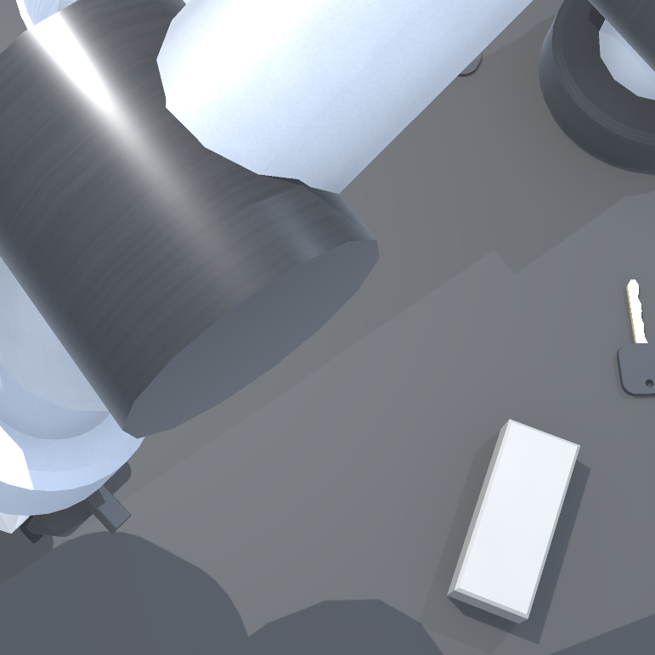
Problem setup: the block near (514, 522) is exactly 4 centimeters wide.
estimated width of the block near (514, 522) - 4 centimeters
